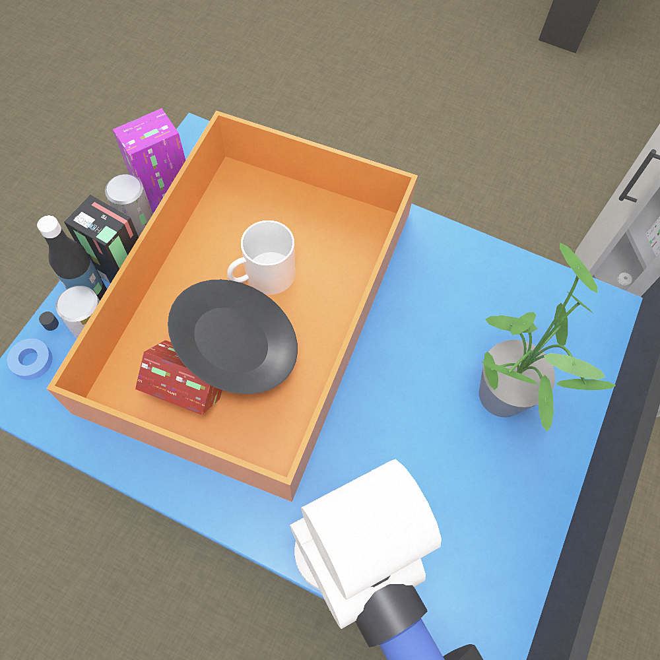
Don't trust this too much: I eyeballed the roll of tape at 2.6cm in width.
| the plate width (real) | 22.3cm. |
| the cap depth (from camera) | 117.7cm. |
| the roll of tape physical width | 6.7cm. |
